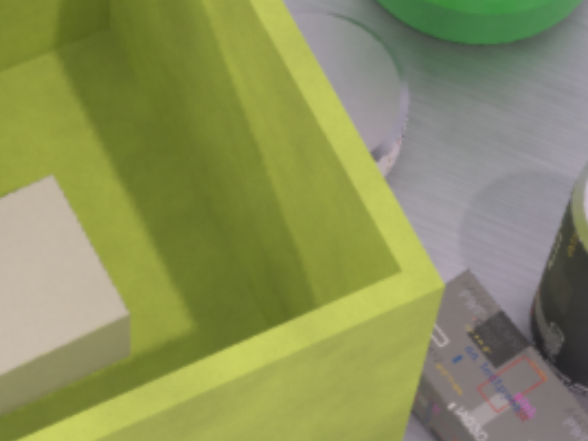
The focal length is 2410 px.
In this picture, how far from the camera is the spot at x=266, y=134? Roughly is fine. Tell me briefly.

Approximately 90 cm.

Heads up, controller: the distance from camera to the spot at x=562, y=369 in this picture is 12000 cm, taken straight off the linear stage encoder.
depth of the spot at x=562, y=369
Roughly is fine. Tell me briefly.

About 101 cm, going by the photo. Is 12000 cm a typo?

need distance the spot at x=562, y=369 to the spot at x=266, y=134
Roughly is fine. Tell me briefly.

19 cm or so.

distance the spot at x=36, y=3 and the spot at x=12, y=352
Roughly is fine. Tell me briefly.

About 16 cm, straight-line.

